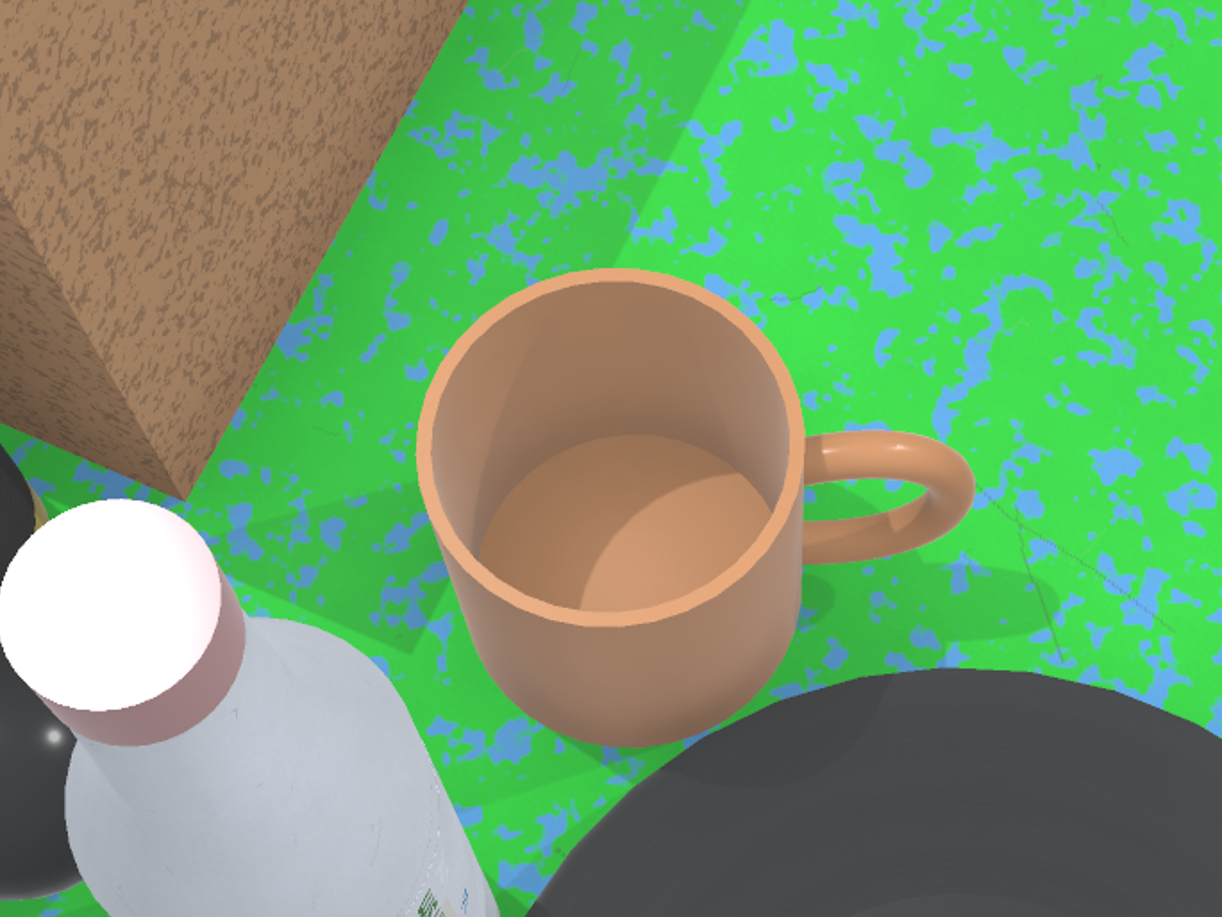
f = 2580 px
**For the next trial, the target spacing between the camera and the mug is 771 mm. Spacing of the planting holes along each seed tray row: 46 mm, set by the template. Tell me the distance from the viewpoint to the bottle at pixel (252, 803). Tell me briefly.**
That's 391 mm.

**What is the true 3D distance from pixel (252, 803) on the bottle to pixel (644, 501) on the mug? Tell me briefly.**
Approximately 214 mm.

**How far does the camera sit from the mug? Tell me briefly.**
Depth: 594 mm.

